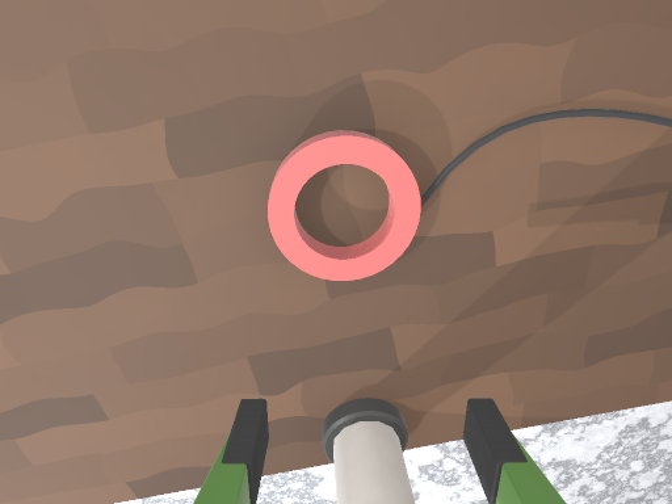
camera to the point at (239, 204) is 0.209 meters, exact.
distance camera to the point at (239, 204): 0.209 meters
